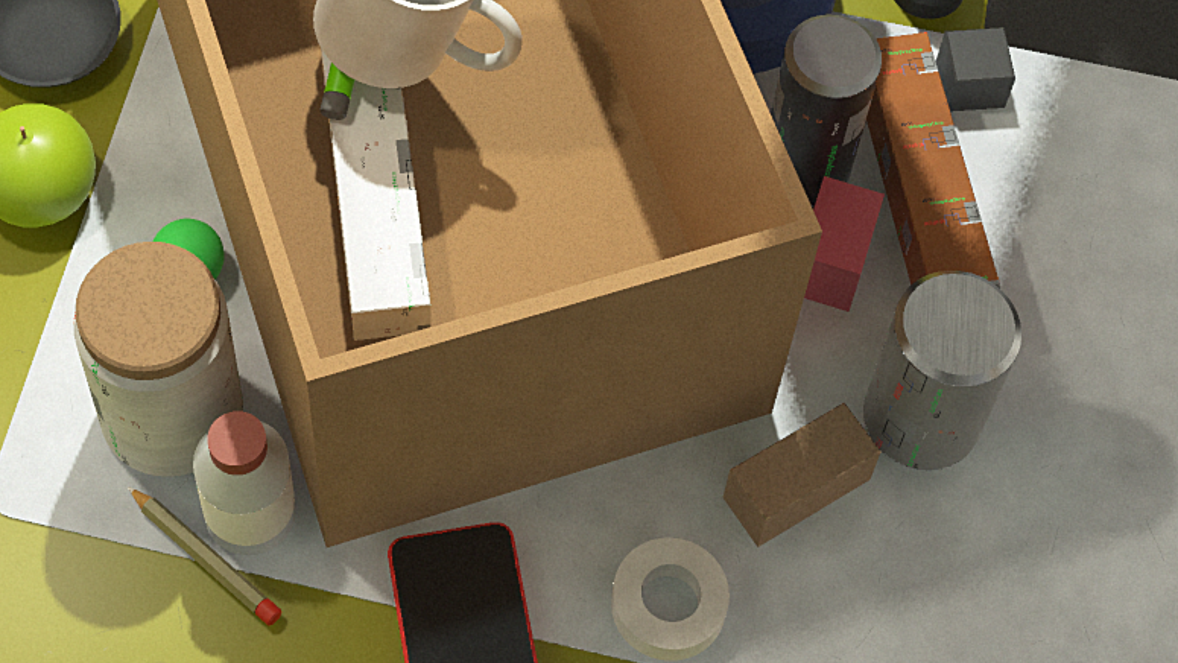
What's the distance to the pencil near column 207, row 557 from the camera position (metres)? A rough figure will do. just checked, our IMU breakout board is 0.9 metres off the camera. 1.4
